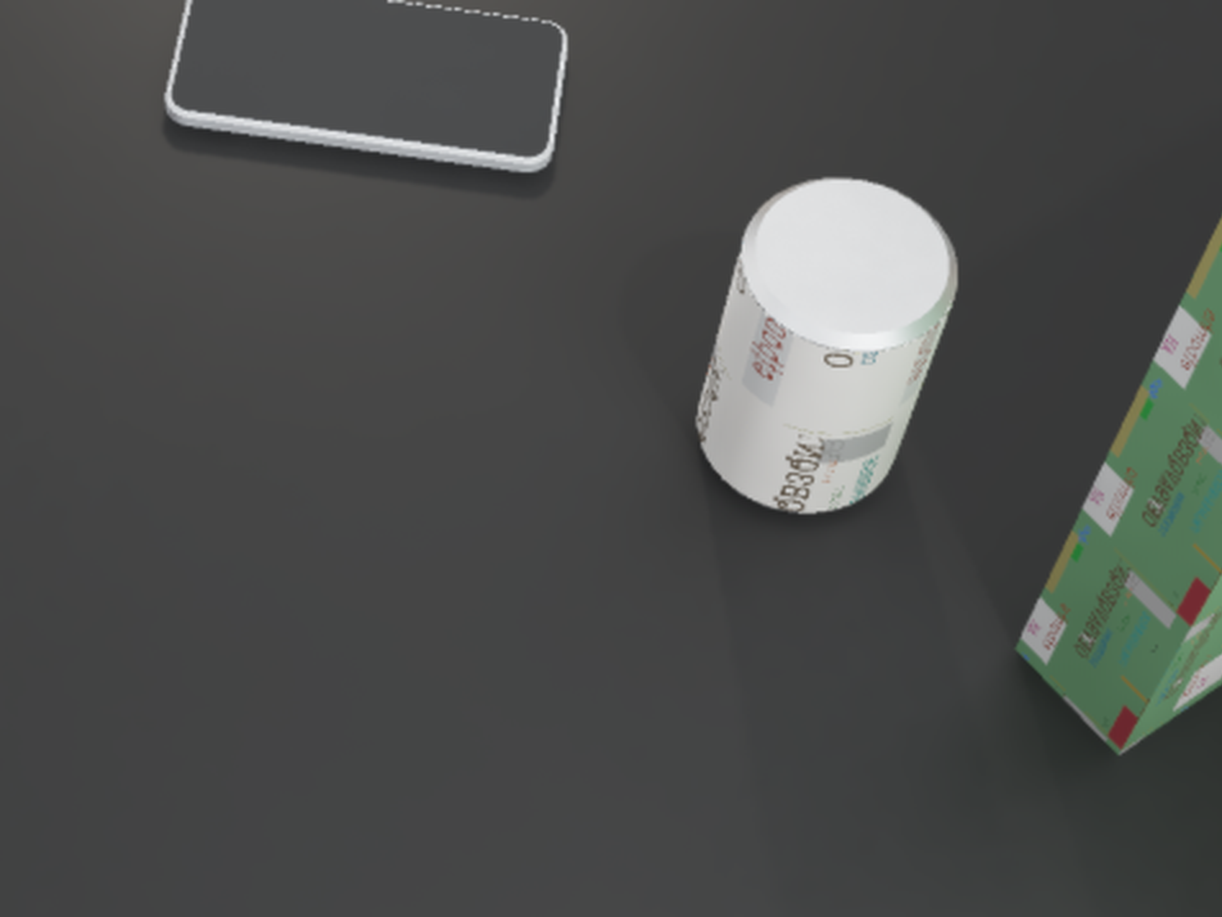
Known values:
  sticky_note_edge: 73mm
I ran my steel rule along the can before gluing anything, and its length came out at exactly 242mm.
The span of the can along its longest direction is 242mm.
